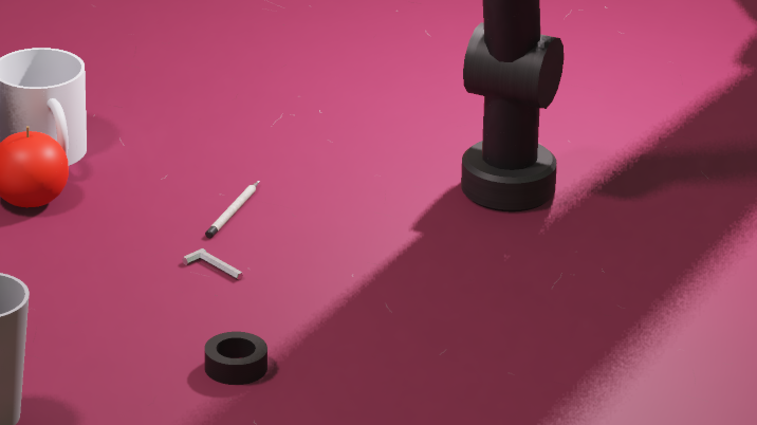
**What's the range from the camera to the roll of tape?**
roughly 2.29 meters

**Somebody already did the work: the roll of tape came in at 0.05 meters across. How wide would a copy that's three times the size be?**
0.15 meters

